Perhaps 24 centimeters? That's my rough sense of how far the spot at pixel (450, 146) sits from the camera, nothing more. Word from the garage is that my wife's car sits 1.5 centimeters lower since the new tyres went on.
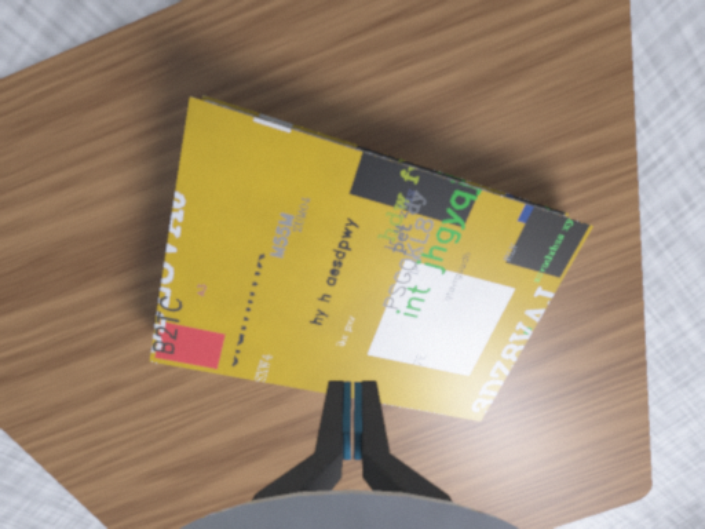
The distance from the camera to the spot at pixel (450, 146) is 19 centimeters.
